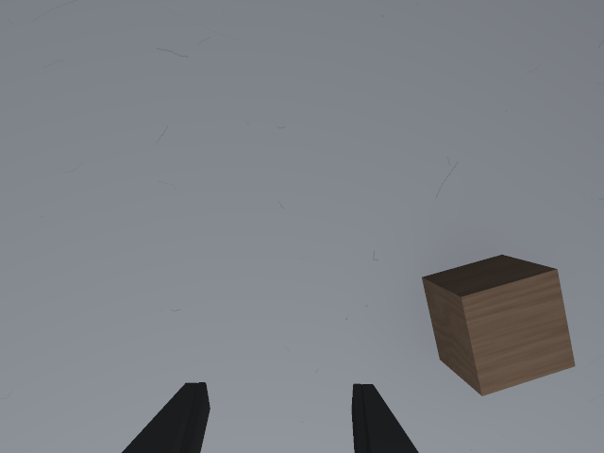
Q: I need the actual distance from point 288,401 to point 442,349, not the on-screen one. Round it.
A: around 3 inches
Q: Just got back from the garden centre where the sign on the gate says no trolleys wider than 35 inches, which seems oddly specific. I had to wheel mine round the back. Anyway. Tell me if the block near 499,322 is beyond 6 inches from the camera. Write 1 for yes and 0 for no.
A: 1
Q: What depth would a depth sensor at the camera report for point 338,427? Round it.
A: around 9 inches
